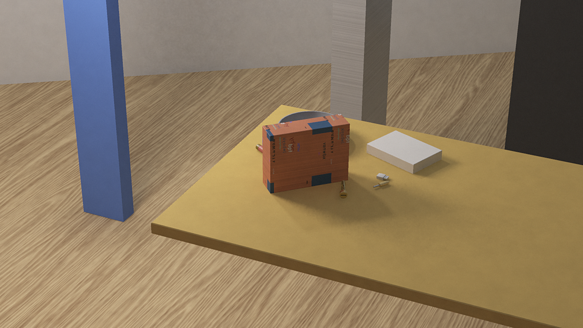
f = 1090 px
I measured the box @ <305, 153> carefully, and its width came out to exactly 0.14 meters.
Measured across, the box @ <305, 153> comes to 0.14 meters.
